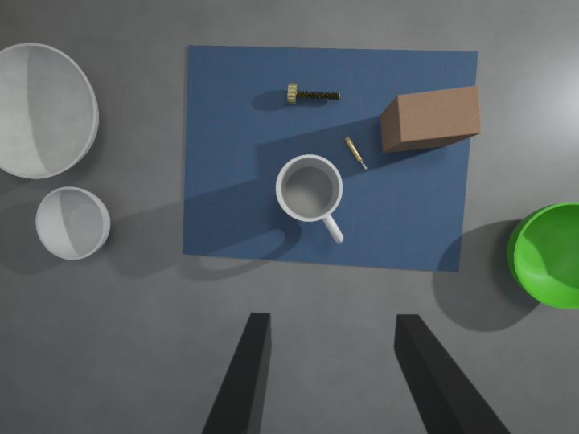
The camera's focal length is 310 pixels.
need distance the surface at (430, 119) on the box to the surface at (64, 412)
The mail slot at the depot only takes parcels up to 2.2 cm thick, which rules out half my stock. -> 61.8 cm
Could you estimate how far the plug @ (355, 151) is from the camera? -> 38.3 cm
